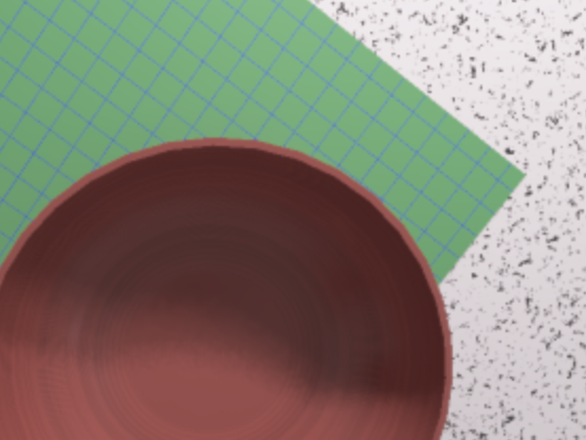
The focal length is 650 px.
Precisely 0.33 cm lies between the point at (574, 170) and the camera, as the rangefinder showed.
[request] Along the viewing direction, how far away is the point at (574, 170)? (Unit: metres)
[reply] That 0.33 cm doesn't fit this picture. I'd estimate 0.33 m.
